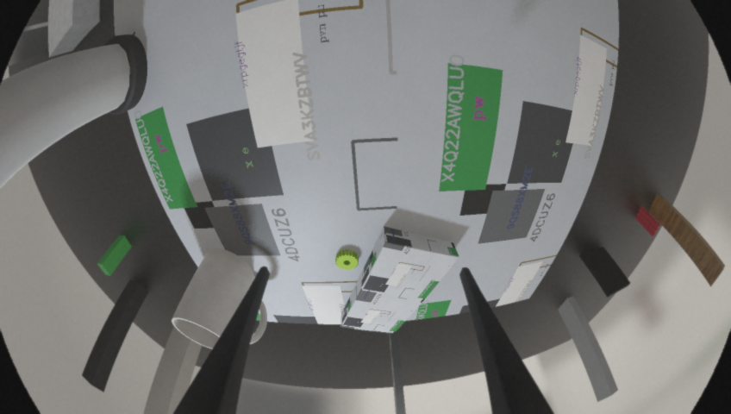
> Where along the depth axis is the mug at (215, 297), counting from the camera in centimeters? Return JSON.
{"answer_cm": 22.4}
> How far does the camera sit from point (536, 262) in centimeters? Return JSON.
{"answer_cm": 31.5}
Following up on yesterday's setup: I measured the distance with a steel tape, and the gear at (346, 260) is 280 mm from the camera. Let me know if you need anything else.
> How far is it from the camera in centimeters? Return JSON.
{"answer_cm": 28}
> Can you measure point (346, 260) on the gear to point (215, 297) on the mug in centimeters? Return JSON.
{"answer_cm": 16.7}
